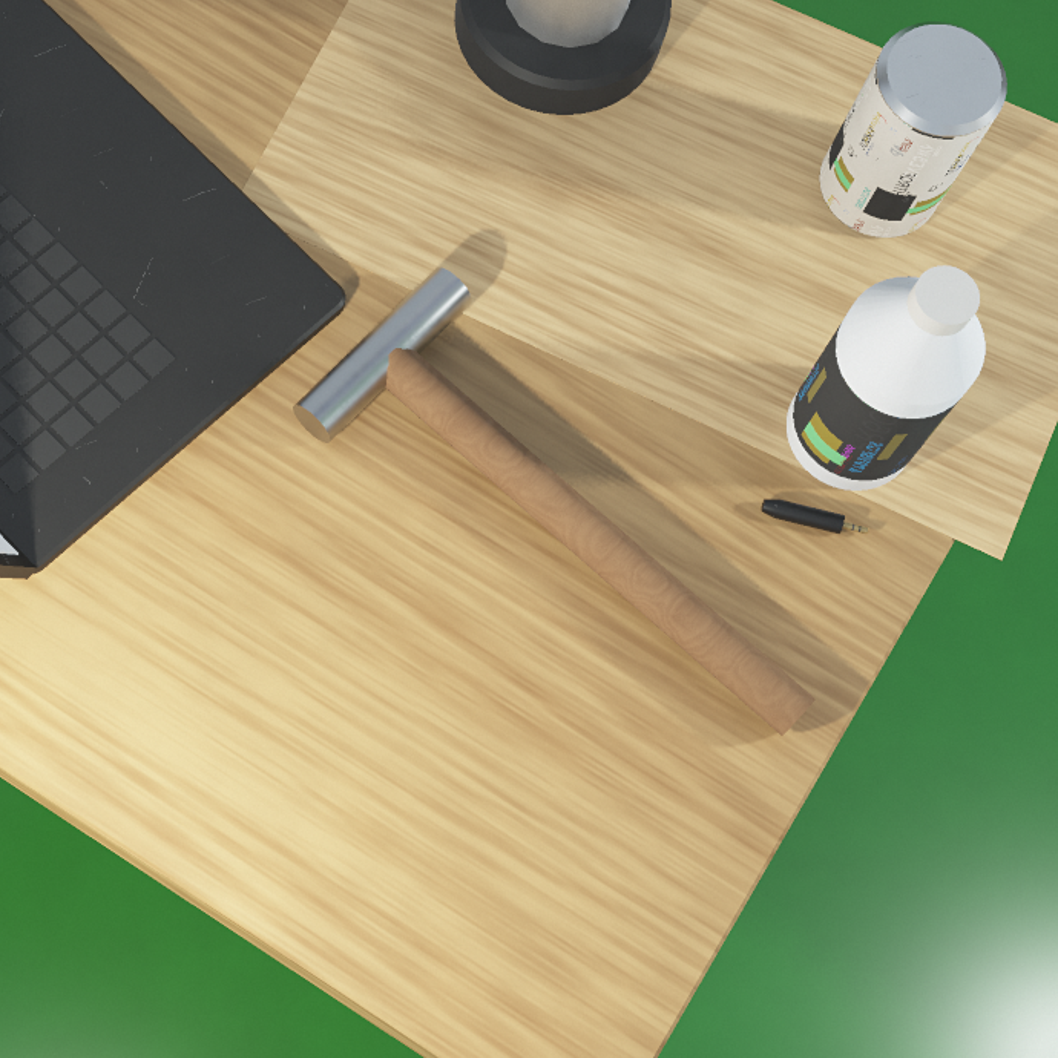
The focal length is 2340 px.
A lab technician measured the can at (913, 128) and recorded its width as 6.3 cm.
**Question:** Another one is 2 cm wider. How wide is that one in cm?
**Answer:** 8.3 cm

